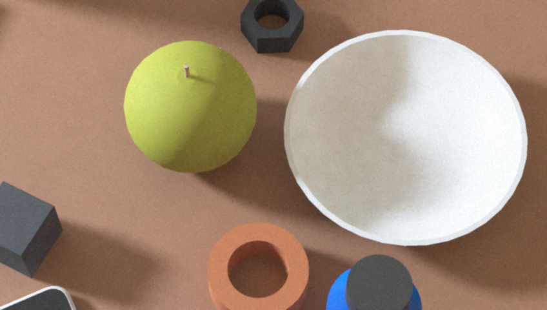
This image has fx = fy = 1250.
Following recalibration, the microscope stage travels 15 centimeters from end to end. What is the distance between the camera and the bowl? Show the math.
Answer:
True size ≈ 13.0 cm
Edge pixels: (285, 122), (526, 152)
Size in pixels = sqrt((526 - 285)^2 + (152 - 122)^2) = 243 px
Distance from the camera = focal length * true size / size in pixels = 1250 * 13.0 / 243 = 66.9 cm
